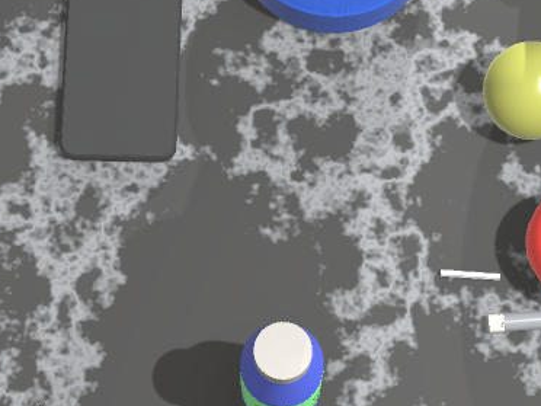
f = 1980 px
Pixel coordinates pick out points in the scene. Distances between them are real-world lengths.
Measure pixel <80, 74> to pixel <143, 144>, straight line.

5.7 cm

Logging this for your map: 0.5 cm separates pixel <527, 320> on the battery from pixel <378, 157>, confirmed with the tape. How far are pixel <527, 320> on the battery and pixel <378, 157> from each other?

I think there's been a mix-up: it looks like 12.9 cm, not 0.5 cm.

